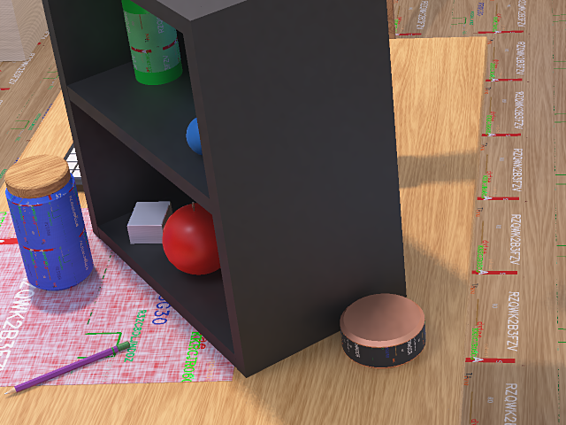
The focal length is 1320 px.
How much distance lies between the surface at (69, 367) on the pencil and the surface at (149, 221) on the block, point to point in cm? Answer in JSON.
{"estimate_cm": 21.7}
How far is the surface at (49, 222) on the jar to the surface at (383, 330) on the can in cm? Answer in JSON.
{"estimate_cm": 38.5}
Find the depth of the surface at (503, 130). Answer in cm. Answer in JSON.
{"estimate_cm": 307.5}
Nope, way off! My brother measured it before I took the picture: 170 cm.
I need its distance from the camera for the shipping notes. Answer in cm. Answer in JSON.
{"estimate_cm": 170}
